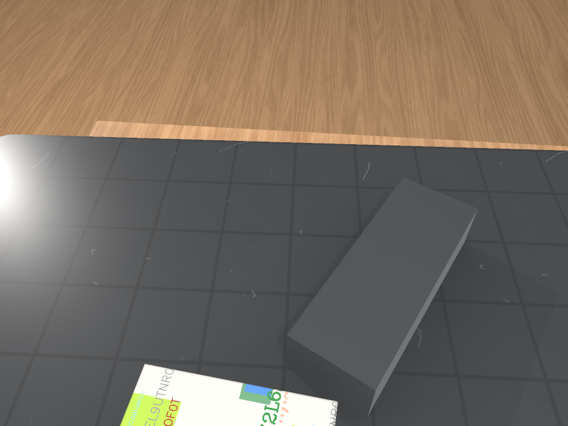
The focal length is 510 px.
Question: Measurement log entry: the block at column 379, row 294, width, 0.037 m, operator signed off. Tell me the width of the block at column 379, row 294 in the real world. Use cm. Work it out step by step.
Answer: Real size ≈ 3.7 cm (your figure)
No estimate is needed, so the answer is 3.7 cm.
